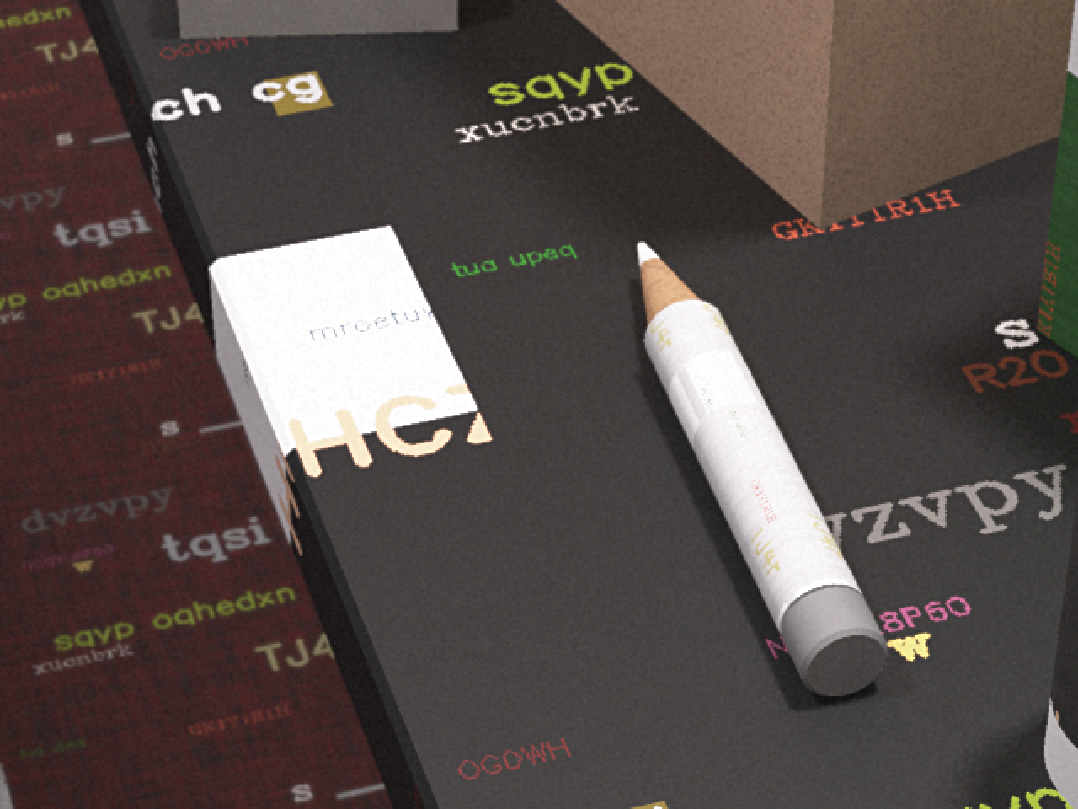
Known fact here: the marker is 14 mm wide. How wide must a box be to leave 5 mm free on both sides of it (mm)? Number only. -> 24
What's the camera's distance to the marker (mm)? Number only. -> 537
